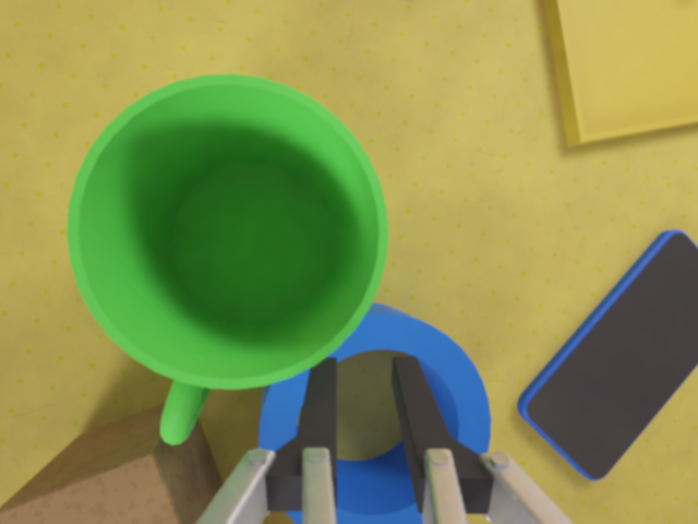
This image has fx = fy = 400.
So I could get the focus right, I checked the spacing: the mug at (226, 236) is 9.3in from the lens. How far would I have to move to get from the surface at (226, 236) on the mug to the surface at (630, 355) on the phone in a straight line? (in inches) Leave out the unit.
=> 11.1
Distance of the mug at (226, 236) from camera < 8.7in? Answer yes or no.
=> no
